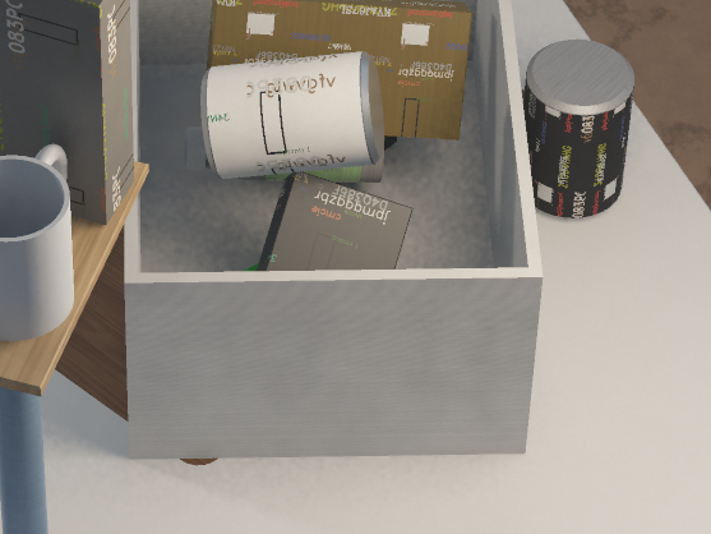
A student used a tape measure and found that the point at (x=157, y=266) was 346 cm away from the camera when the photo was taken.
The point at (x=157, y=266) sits 346 cm from the camera.
